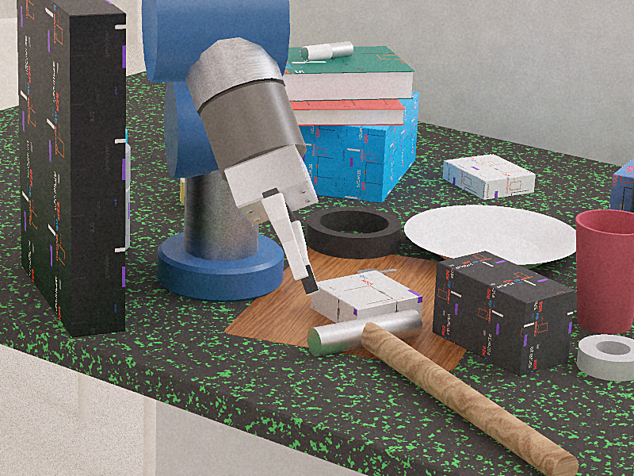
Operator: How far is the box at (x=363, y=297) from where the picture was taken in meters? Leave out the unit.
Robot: 1.6
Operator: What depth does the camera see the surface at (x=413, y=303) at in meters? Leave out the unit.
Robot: 1.6
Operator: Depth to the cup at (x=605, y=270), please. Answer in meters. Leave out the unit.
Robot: 1.6
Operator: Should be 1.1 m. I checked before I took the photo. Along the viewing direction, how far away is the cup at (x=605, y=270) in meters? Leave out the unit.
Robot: 1.1
